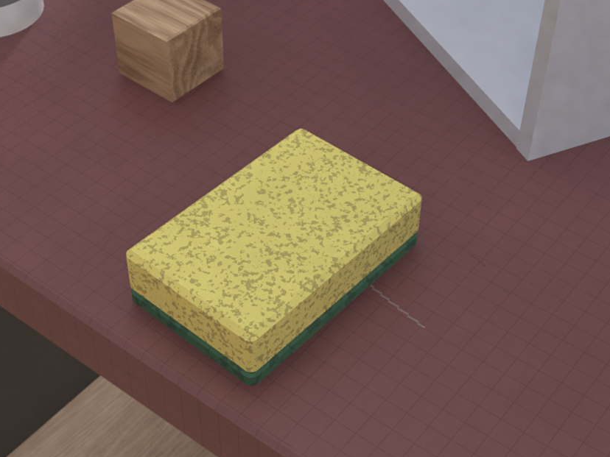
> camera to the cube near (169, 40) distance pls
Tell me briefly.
0.44 meters from the camera.
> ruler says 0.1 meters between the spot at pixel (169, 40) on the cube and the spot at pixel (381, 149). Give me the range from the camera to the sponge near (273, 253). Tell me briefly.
0.38 meters from the camera.
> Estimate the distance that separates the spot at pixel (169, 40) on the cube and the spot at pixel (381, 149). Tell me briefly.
It comes to 0.1 meters.
